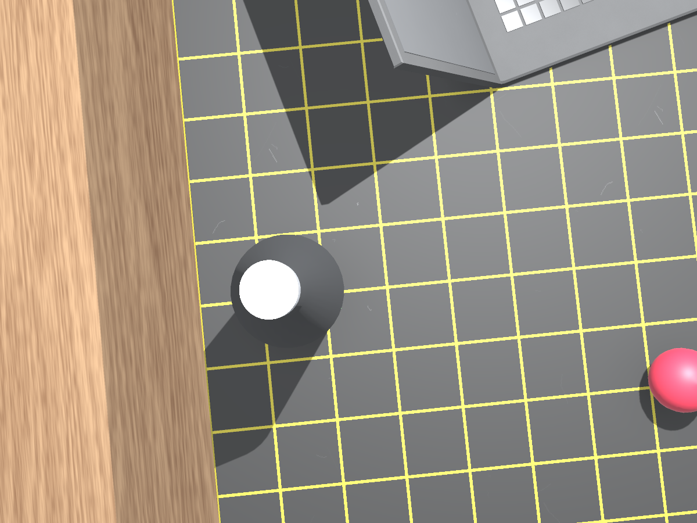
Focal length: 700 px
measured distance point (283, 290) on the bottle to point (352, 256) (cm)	30.5
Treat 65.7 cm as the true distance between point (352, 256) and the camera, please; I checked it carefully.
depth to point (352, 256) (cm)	65.7
